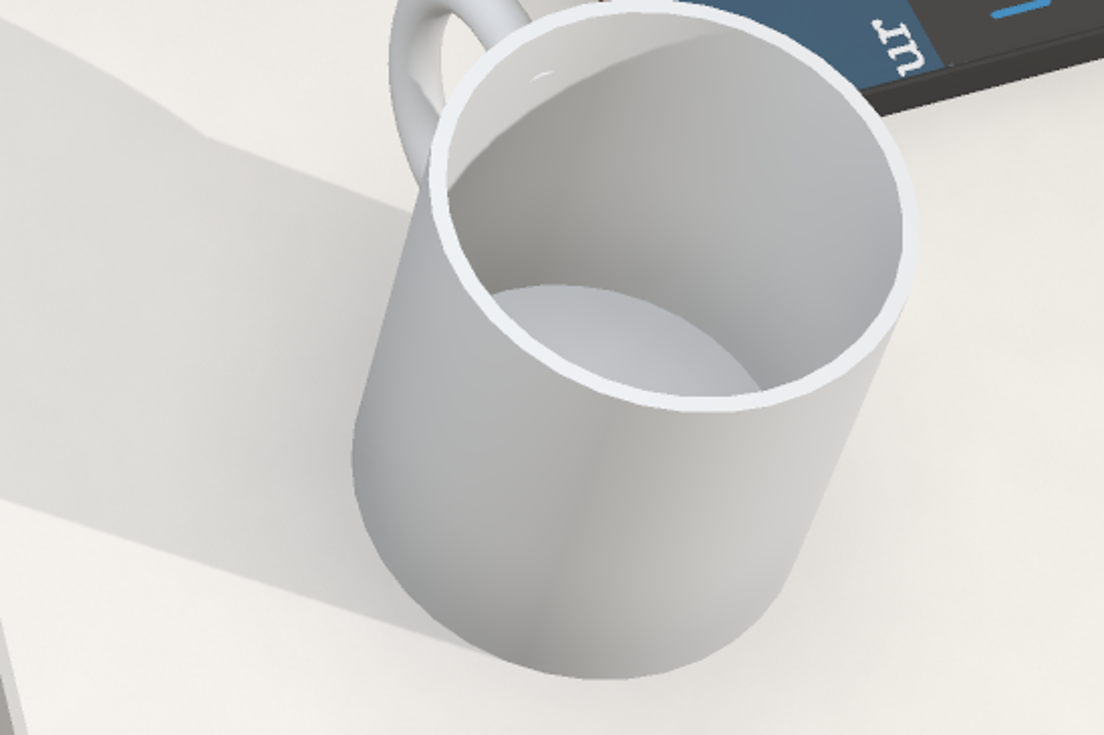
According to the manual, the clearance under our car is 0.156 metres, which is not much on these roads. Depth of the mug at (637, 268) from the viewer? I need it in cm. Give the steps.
Actual size ~ 12.5 cm
Opposite edges: (554, 672), (681, 2)
Apparent size = sqrt((681 - 554)**2 + (672 - 2)**2) = 682 px
Focal length ~ 5040 px
Distance = focal length * actual size / apparent size = 5040 * 12.5 / 682 = 92.4 cm
